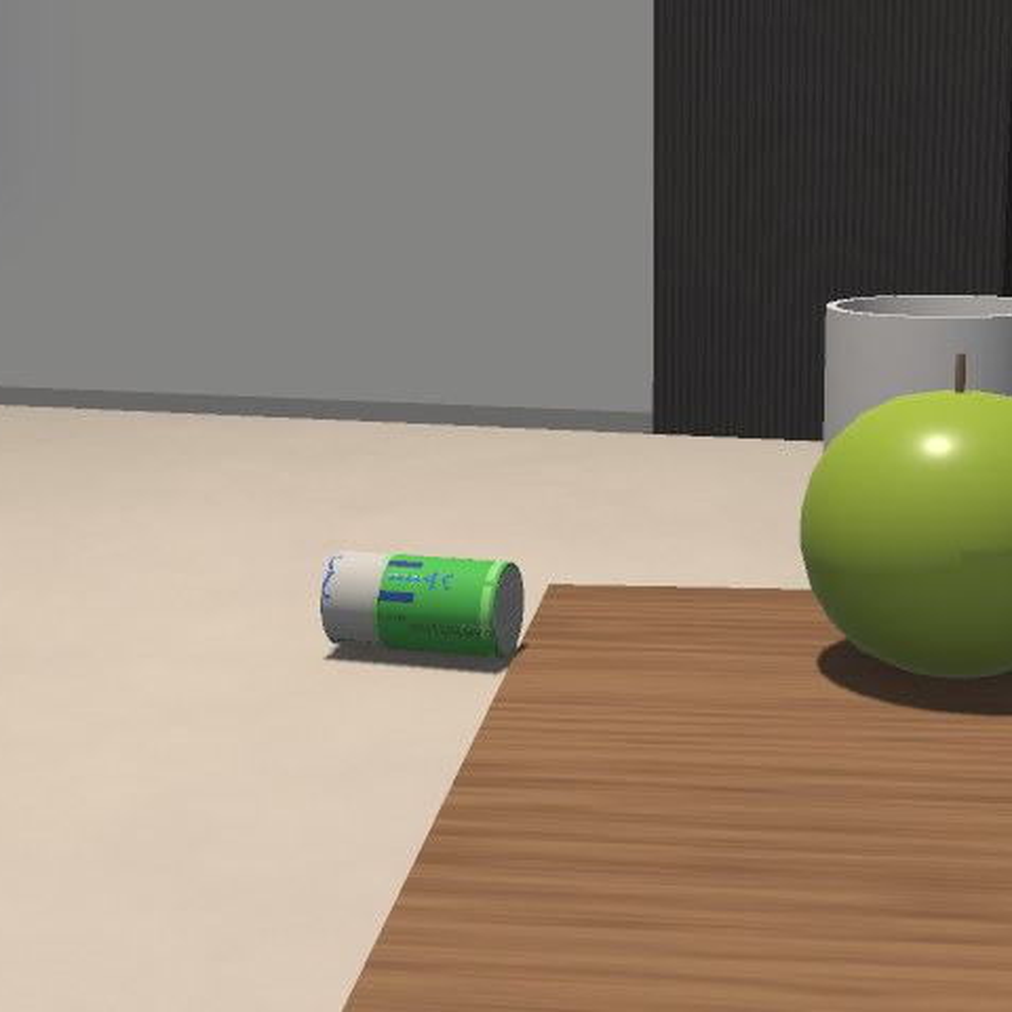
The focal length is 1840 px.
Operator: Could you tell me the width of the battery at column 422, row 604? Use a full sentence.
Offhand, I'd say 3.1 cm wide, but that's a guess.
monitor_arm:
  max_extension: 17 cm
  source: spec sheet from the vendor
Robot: For the battery at column 422, row 604, the width is 2.5 cm.
